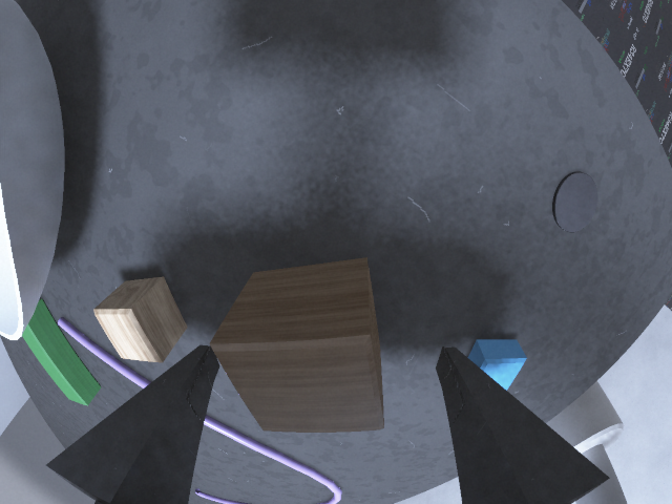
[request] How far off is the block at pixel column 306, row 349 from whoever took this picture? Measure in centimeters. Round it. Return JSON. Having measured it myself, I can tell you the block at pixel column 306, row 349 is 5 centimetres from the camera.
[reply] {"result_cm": 5}
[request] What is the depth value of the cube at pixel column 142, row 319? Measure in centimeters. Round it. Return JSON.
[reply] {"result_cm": 7}
